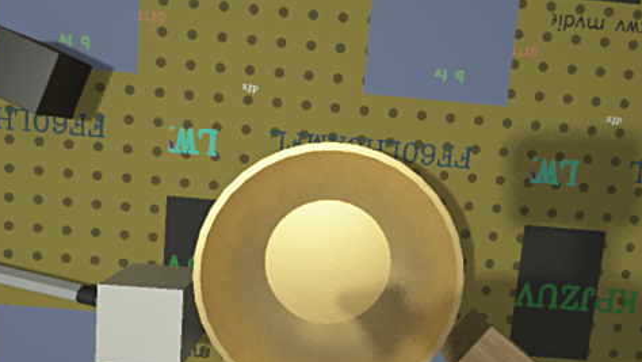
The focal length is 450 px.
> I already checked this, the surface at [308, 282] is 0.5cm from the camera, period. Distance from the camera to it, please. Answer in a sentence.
0.5cm can't be right. It looks like about 23.4cm.
